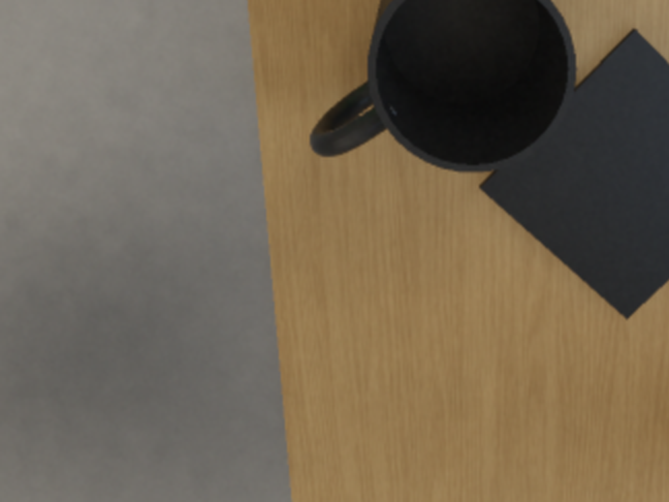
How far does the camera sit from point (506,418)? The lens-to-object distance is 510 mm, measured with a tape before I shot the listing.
510 mm
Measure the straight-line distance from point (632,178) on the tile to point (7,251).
~286 mm
